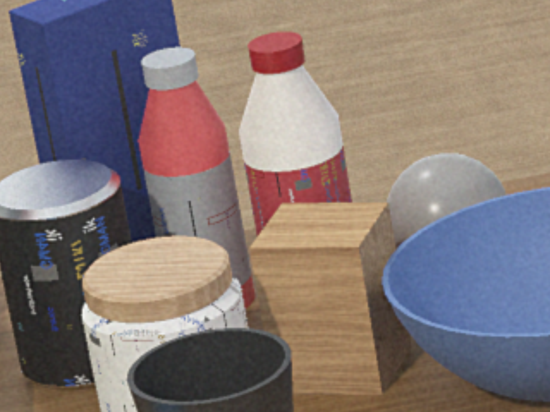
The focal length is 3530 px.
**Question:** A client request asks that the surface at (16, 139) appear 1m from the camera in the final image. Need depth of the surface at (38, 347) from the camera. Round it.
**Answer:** 1.9m

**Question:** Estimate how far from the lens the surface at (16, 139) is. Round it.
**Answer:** 4.7m

